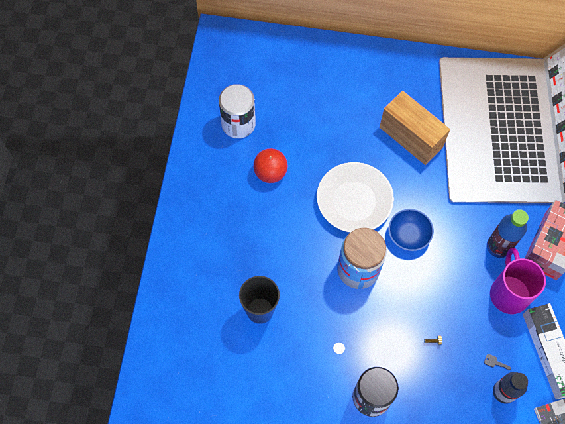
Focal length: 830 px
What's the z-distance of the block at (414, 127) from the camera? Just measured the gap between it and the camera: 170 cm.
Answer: 170 cm.
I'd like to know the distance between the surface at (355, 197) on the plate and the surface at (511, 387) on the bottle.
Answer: 49 cm.
